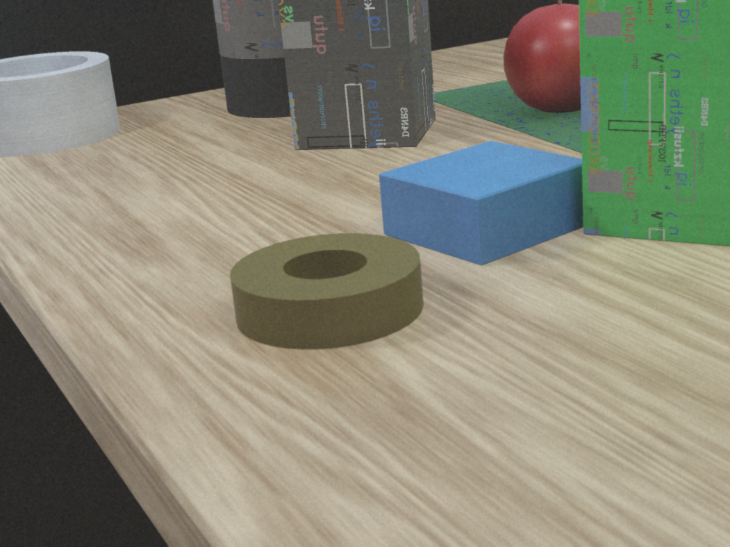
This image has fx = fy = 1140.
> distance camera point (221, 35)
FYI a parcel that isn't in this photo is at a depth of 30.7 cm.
Approx. 77.4 cm
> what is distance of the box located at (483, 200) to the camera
Approx. 46.1 cm
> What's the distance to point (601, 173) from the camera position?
Approx. 47.9 cm
